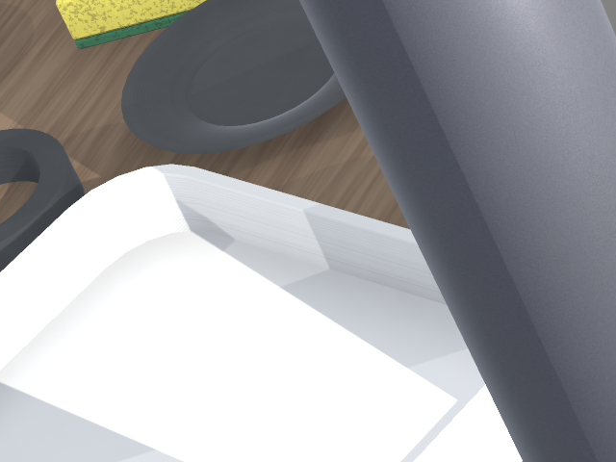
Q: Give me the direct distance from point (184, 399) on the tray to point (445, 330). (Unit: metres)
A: 0.129 meters.
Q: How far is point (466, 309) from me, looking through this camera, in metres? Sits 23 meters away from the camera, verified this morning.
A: 23 meters can't be right. It looks like about 1.011 meters.
